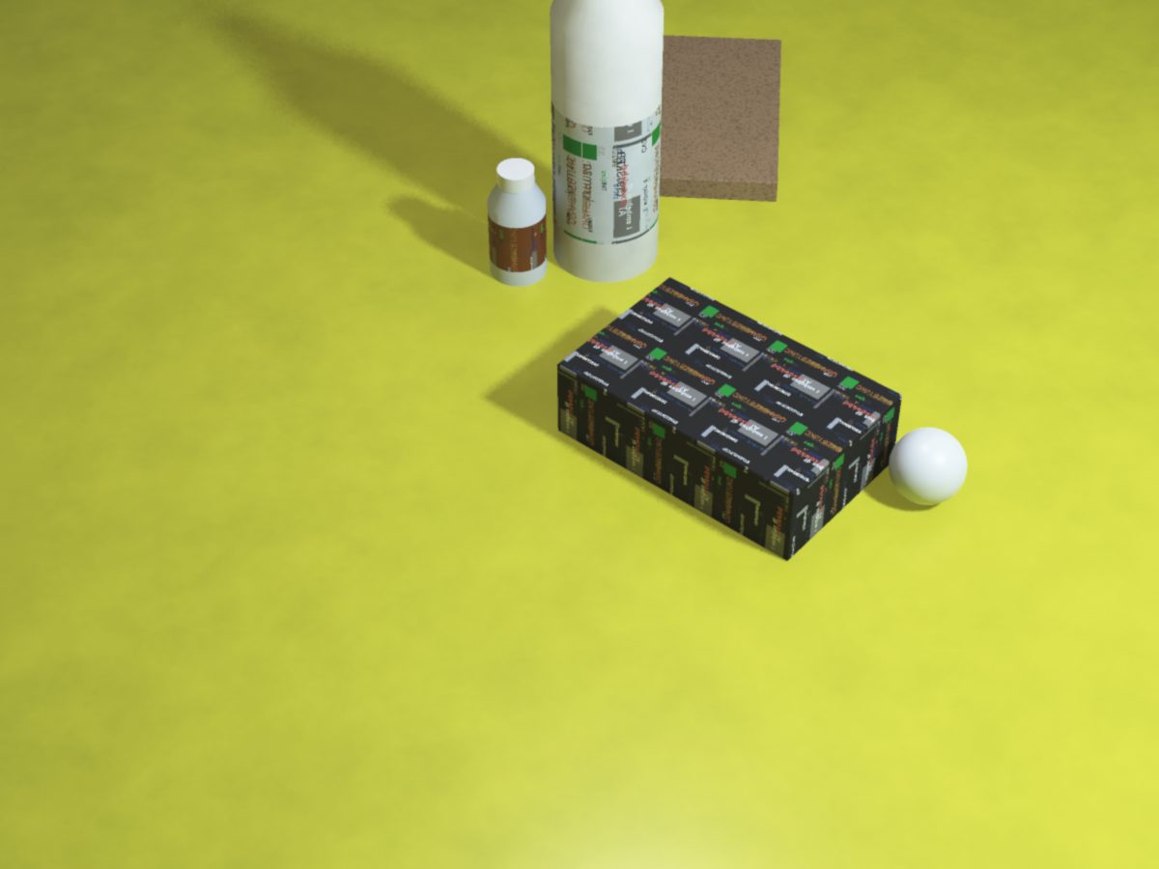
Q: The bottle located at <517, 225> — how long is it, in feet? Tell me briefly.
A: I'd put the bottle located at <517, 225> at 0.4 feet.
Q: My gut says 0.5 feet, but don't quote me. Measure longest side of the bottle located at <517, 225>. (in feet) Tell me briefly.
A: It measures roughly 0.4 feet.
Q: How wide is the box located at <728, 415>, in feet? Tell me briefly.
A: Around 0.5 feet, I'd say.
